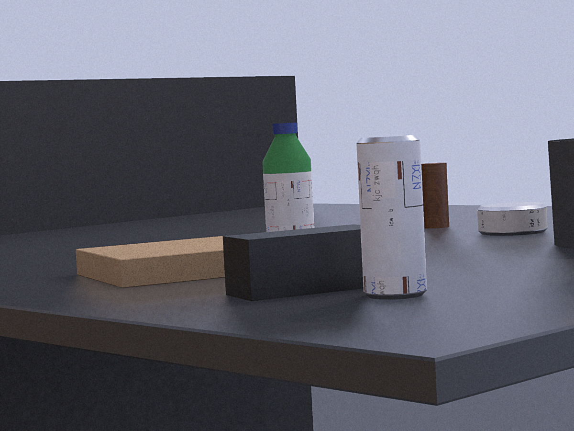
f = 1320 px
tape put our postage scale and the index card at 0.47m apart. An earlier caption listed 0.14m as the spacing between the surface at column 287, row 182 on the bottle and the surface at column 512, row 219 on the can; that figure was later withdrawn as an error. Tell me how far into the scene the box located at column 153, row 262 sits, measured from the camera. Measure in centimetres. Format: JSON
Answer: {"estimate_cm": 128.4}
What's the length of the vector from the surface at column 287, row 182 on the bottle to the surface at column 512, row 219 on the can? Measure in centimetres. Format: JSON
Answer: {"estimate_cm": 27.6}
